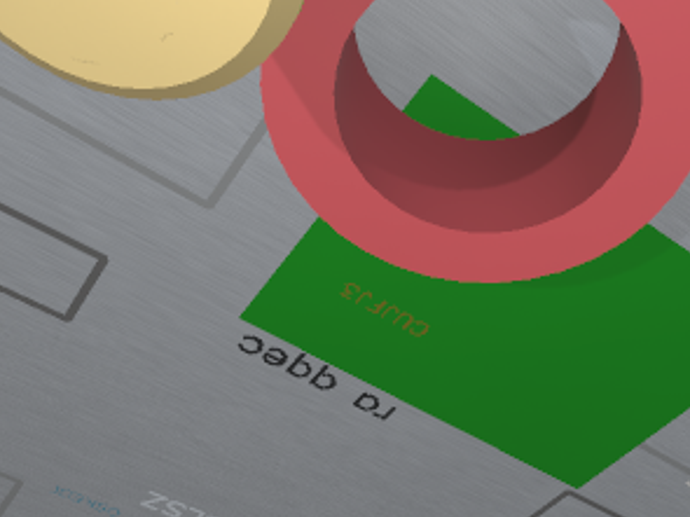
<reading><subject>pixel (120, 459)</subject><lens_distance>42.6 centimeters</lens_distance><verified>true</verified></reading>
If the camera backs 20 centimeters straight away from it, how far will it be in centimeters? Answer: 62.6
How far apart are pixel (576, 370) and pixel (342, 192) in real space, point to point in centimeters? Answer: 15
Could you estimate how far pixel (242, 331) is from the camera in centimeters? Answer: 36.8
